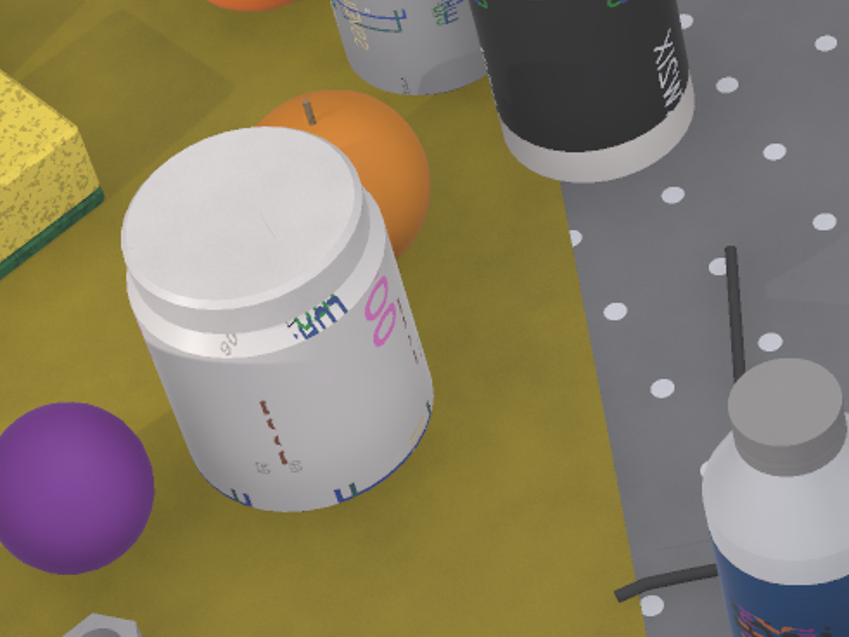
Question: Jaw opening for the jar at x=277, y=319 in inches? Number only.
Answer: 3.1

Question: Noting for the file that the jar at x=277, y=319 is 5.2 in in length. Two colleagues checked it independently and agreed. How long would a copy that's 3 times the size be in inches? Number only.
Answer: 15.6

